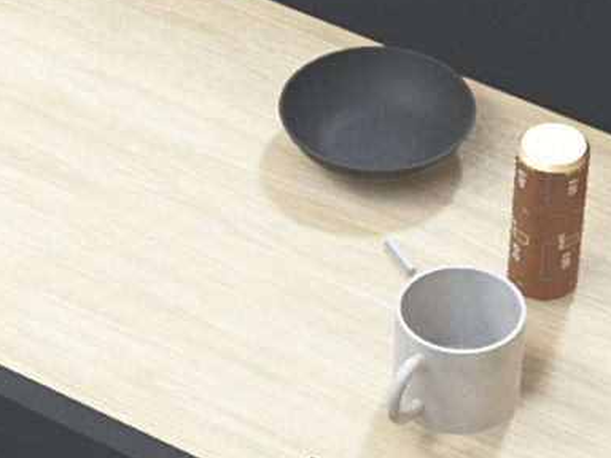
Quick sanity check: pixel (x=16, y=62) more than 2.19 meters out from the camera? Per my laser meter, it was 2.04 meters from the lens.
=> nope
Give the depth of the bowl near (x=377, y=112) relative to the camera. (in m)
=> 2 meters
